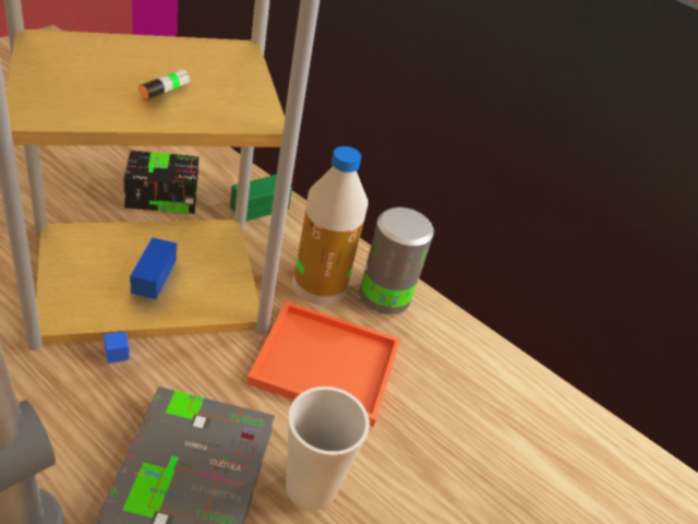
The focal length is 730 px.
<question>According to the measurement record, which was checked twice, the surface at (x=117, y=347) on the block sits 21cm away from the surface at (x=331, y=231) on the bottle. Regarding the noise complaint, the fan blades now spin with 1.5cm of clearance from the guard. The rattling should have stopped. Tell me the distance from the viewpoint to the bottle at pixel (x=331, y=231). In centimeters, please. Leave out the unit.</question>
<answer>66.4</answer>
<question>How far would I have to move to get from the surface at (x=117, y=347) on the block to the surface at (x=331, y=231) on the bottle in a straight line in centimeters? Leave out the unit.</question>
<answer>21</answer>
